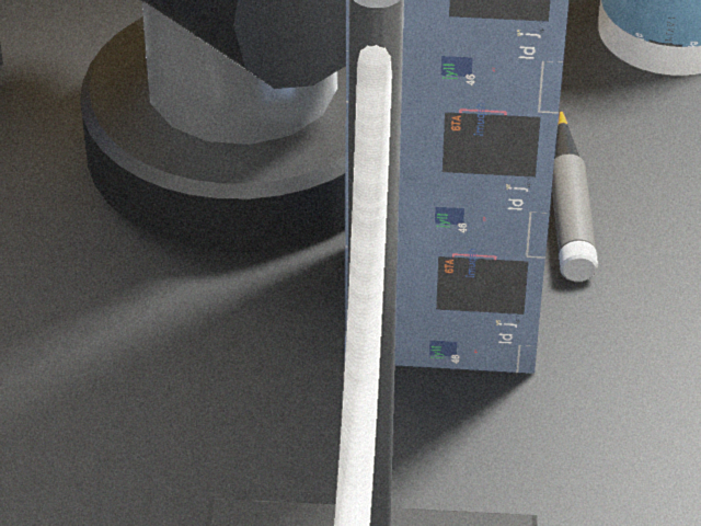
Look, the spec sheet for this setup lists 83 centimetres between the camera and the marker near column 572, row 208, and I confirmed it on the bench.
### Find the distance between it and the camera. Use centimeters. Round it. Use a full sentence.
Measured from the camera, the marker near column 572, row 208 is 83 centimetres away.

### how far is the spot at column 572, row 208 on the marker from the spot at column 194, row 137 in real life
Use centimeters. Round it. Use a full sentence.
A string stretched from the spot at column 572, row 208 on the marker to the spot at column 194, row 137 would measure 15 centimetres.

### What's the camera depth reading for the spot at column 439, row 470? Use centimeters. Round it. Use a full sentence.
The distance between the lens and the spot at column 439, row 470 is 75 centimetres.

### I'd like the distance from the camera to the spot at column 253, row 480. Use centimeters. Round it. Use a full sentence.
Seen from the camera, the spot at column 253, row 480 lies at a depth of 75 centimetres.

